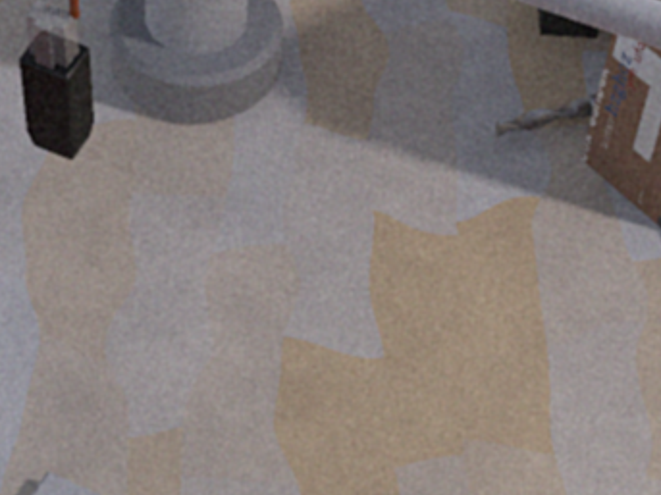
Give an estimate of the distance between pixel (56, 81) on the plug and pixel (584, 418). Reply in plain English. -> From pixel (56, 81) on the plug to pixel (584, 418) it is 0.464 m.
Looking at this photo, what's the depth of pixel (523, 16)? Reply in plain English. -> In camera coordinates, pixel (523, 16) has a depth of 1.086 m.
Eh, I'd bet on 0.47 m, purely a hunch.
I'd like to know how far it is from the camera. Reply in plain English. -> Pixel (523, 16) has a depth from the camera of 1.086 m.
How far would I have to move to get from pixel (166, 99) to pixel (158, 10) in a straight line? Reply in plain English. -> The Euclidean distance from pixel (166, 99) to pixel (158, 10) measures 0.047 m.
